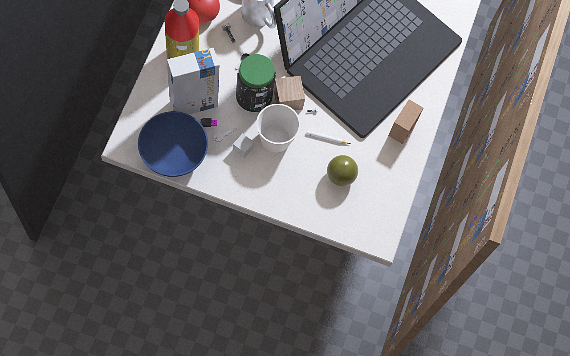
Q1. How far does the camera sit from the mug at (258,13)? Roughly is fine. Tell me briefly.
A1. Close to 7 ft.

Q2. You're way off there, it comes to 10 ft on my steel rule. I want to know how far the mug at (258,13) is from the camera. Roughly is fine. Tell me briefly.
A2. 10 ft.

